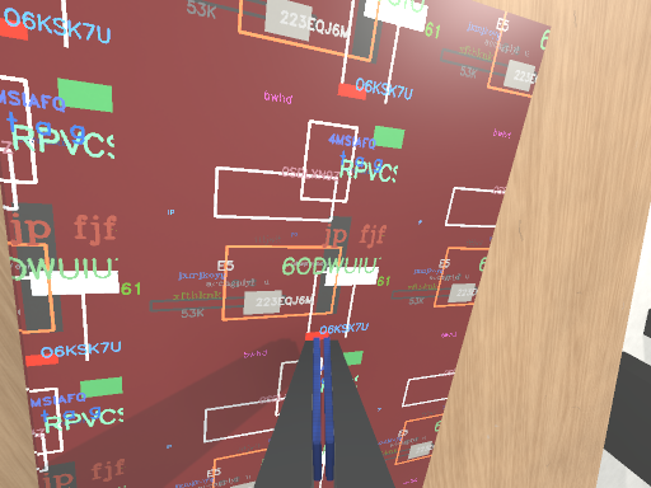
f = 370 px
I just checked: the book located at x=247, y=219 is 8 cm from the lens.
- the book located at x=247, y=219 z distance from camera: 8 cm
